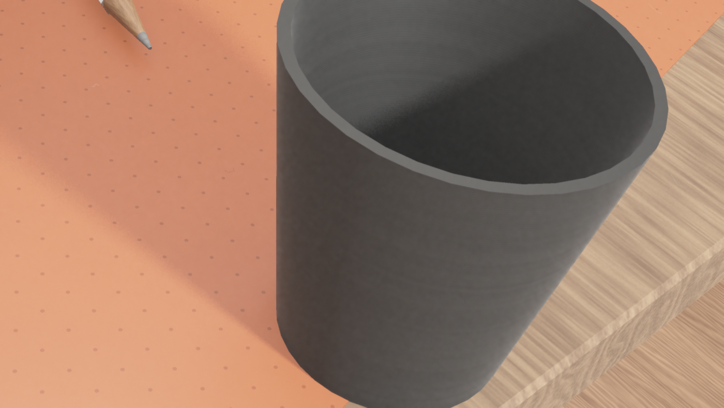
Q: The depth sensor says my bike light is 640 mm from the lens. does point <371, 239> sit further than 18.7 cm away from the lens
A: yes
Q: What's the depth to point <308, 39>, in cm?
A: 28.7 cm
